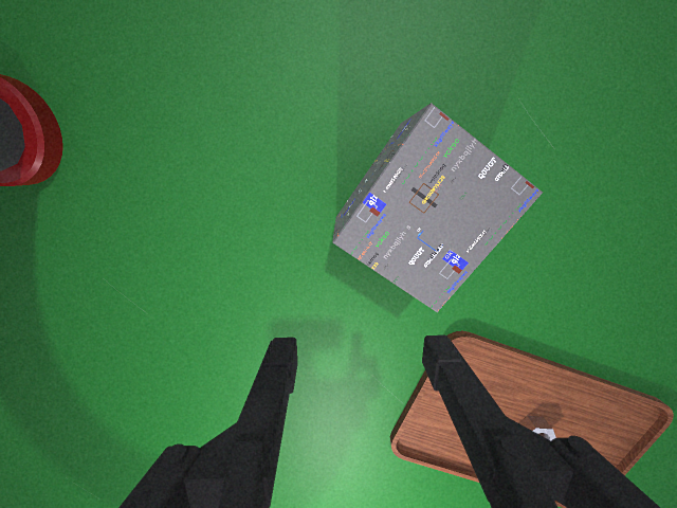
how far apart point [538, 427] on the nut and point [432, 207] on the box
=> 30.2 centimeters.
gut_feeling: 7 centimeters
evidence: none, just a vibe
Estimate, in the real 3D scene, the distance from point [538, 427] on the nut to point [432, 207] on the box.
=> 30.2 centimeters.
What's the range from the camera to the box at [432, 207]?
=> 18.1 centimeters.
